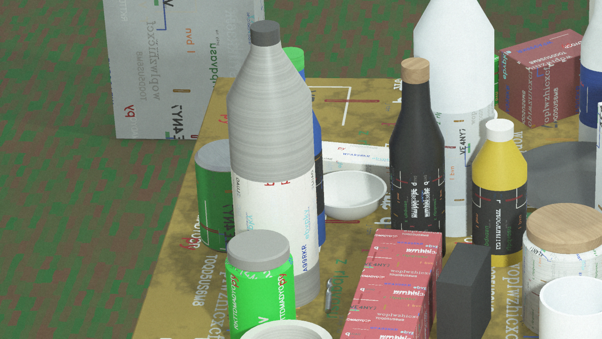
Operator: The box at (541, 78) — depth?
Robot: 245 cm
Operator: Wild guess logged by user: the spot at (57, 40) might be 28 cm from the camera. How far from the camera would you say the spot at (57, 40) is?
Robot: 443 cm
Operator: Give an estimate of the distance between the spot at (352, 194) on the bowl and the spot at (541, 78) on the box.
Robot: 30 cm
